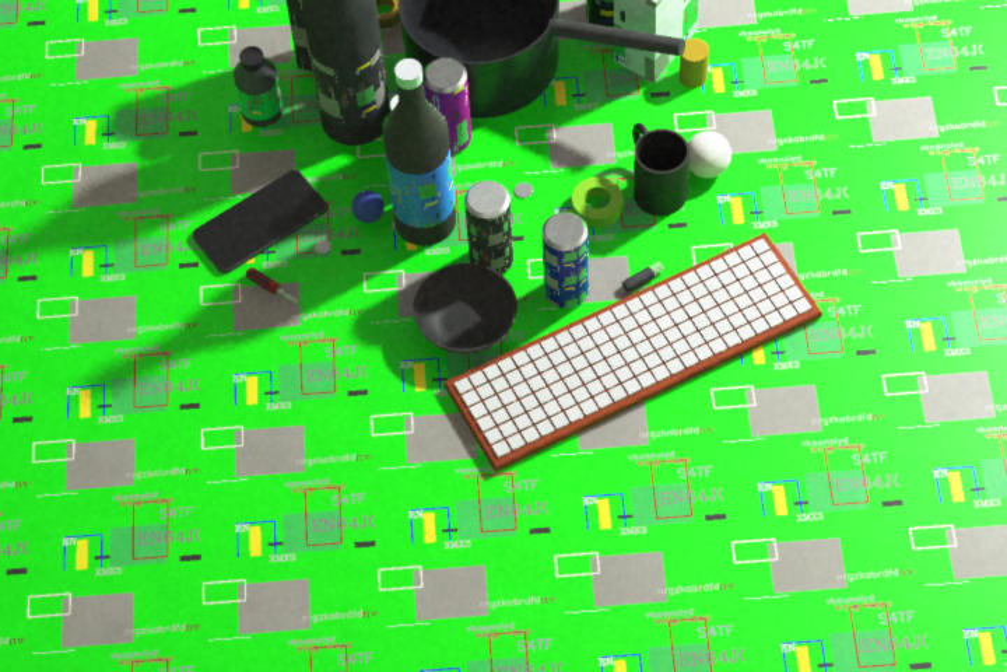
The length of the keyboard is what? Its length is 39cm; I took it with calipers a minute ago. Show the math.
Actual size ≈ 39.0 cm (your figure)
So the length is 39.0 cm.
